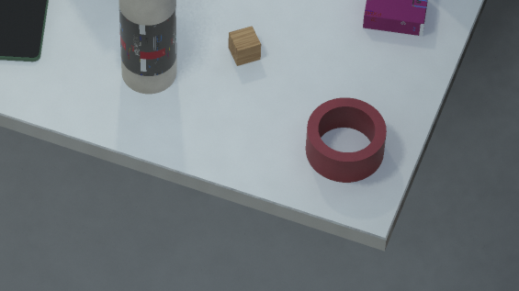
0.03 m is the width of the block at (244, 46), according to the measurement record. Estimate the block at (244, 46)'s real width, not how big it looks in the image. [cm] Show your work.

Physical size = 3.0 cm (from the question)
There's nothing to calculate: the width is 3.0 cm.
